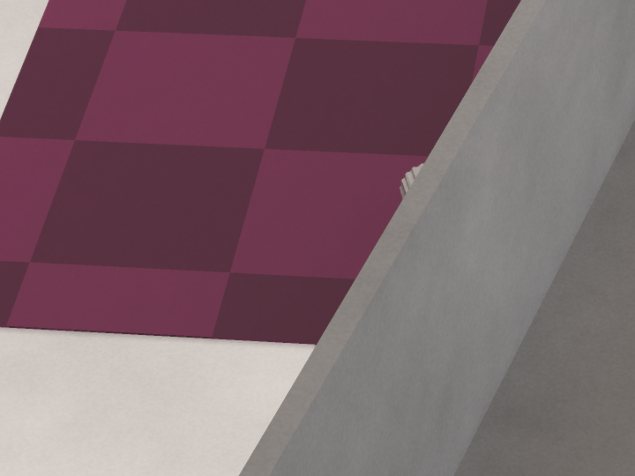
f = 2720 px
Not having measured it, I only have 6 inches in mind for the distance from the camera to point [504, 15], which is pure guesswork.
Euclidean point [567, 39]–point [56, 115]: 6 inches
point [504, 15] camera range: 25 inches
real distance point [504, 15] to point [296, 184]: 3 inches
